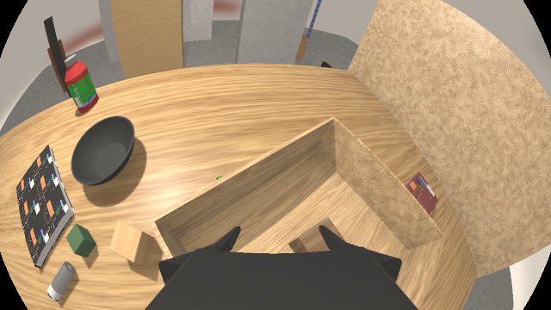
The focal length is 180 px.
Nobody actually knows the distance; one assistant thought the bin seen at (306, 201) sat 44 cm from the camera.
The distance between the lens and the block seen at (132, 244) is 12.4 cm.
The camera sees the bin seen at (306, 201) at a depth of 23.1 cm.
